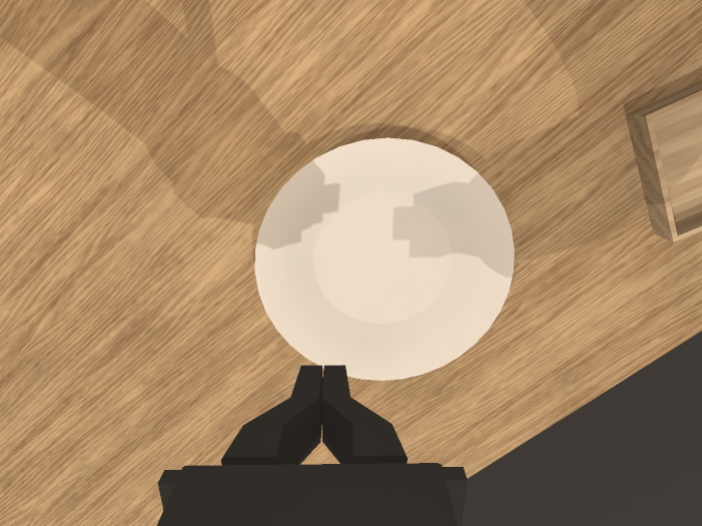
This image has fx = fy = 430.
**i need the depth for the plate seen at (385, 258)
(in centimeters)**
31.1 cm

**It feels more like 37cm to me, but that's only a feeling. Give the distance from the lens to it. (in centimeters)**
31.1 cm

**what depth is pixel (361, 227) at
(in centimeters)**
30.3 cm

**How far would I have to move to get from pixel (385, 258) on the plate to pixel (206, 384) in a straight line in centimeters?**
18.2 cm

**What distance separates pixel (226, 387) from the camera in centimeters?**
35.6 cm

